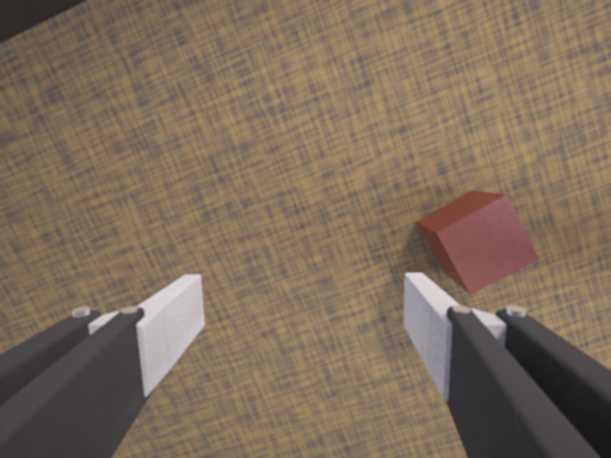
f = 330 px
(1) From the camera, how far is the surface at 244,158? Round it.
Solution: roughly 0.28 metres
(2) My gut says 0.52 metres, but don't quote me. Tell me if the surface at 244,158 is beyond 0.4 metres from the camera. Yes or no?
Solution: no
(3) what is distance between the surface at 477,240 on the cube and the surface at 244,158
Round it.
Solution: roughly 0.19 metres
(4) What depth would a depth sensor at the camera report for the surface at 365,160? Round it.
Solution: roughly 0.27 metres
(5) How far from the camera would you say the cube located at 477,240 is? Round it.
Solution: roughly 0.23 metres
